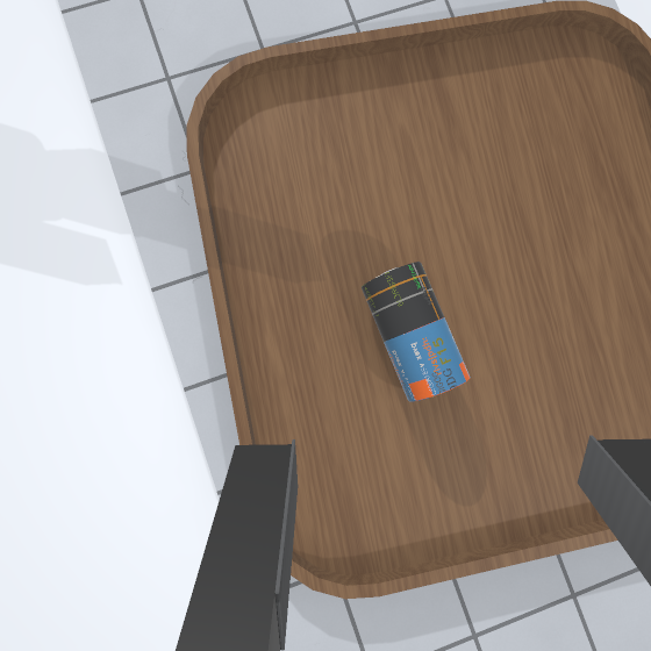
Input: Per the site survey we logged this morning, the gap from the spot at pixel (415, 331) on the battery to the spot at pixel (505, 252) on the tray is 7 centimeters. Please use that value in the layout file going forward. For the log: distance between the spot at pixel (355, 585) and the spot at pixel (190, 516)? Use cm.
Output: 8 centimeters
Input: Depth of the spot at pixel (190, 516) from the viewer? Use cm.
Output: 20 centimeters
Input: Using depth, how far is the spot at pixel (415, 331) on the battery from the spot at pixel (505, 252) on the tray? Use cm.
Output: 7 centimeters
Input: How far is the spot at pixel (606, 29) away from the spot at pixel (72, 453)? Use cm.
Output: 33 centimeters
